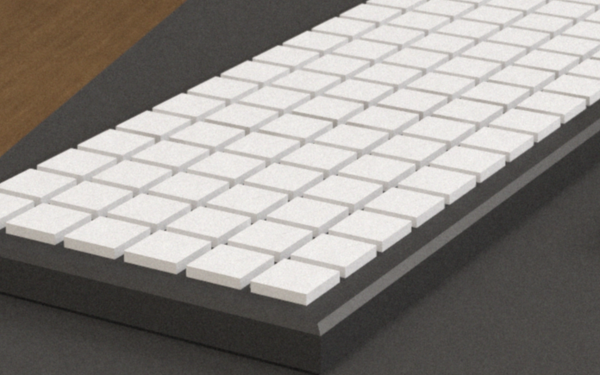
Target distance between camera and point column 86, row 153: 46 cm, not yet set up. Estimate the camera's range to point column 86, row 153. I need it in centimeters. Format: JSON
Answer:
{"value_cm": 60}
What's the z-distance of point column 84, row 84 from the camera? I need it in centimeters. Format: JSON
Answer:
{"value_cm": 301.7}
